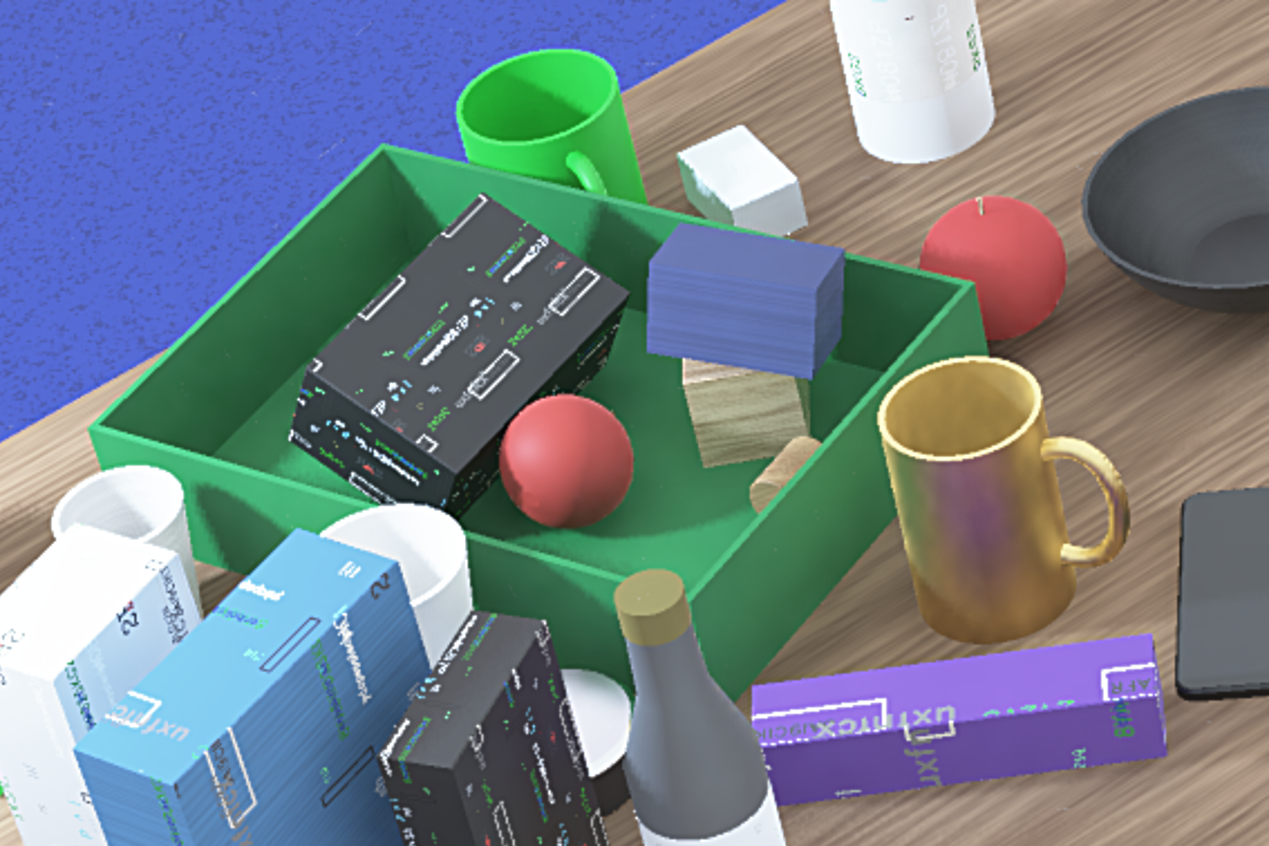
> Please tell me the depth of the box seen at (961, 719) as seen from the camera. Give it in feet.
7.3 ft.
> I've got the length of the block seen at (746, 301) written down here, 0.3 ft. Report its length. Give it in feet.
0.3 ft.
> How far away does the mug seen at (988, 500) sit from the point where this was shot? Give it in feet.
7 ft.
